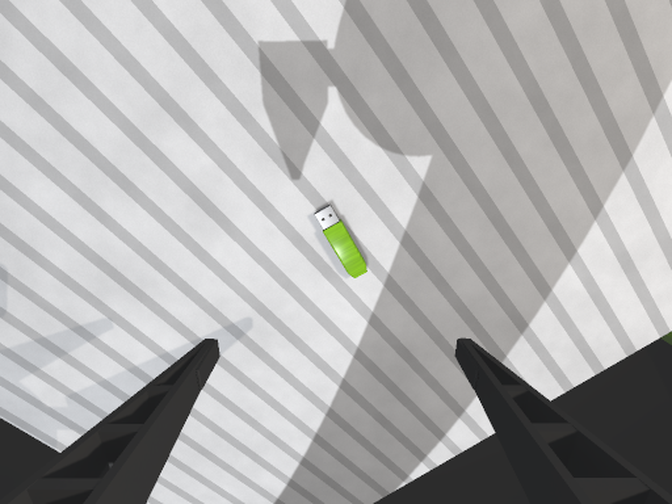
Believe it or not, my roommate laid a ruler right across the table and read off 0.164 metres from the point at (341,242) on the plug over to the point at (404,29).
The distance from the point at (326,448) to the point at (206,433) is 0.137 metres.
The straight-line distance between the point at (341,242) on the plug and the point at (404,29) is 0.164 metres.
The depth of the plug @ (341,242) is 0.272 metres.
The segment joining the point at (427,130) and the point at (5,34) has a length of 0.309 metres.
